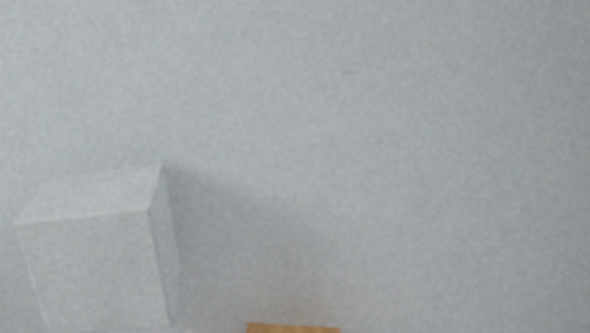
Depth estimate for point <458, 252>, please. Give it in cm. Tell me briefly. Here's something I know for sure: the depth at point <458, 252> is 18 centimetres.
18 centimetres.
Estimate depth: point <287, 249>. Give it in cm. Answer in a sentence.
It's 16.6 centimetres away.
